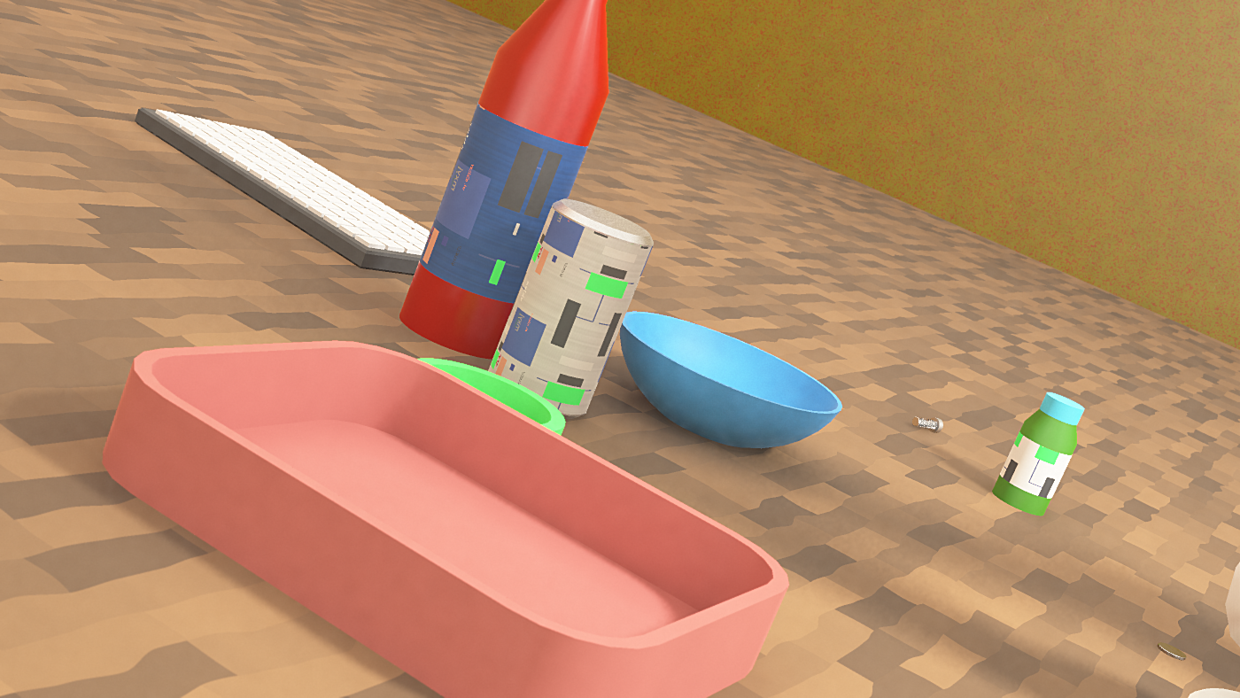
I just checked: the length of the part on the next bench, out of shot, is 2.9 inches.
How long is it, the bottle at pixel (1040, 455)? 3.5 inches.
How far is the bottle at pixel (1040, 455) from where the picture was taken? 50.5 inches.
